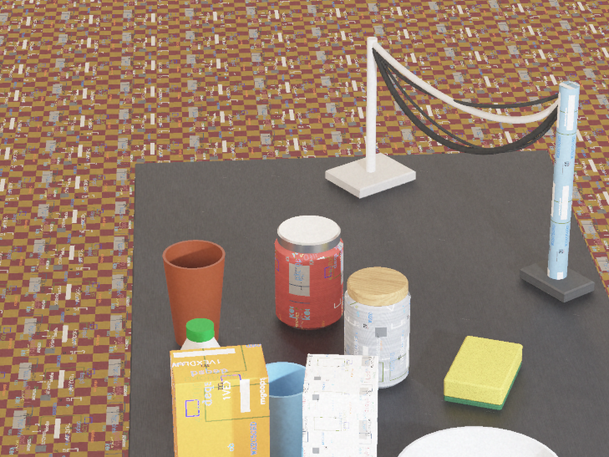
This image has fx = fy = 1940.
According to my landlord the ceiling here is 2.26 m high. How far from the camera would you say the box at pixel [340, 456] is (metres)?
1.87 m
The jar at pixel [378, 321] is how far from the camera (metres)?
2.17 m
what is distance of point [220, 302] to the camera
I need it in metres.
2.29 m
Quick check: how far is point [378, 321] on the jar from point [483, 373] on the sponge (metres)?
0.14 m
